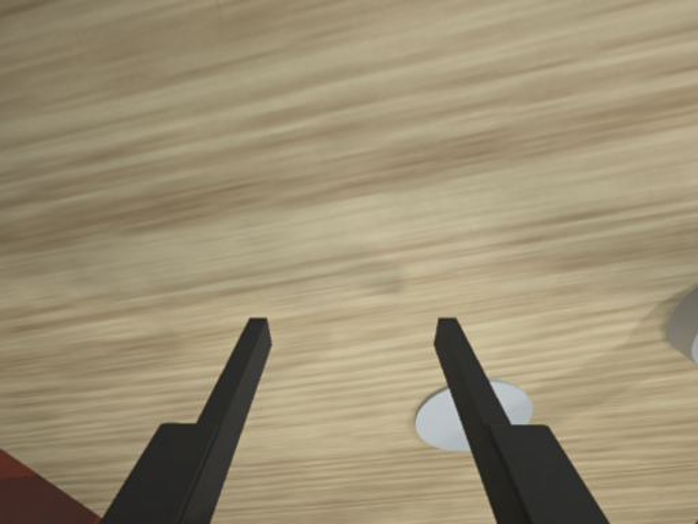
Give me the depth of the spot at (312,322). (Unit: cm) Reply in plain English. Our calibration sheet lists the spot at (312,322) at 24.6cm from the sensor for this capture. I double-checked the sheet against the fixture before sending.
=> It's 24.6cm away.
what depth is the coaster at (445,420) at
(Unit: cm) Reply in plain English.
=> The camera is 30.8cm from the coaster at (445,420).
